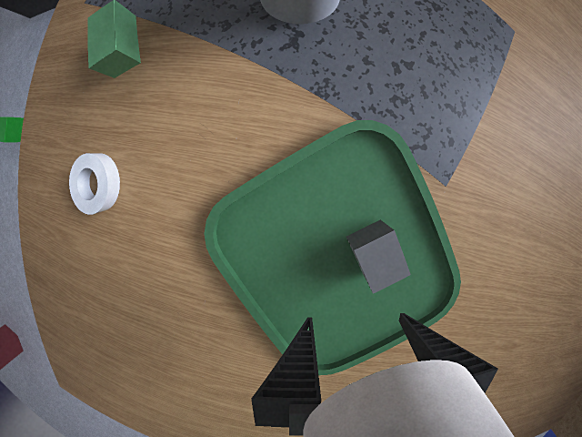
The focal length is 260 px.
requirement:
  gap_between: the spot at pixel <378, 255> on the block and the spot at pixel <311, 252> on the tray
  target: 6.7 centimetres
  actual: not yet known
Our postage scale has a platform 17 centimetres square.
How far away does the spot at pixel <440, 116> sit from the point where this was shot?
about 19.5 centimetres
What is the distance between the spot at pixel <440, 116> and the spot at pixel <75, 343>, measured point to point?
about 54.5 centimetres
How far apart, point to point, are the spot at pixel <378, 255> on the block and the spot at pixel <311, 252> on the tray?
about 6.1 centimetres
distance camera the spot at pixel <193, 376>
about 26.4 centimetres
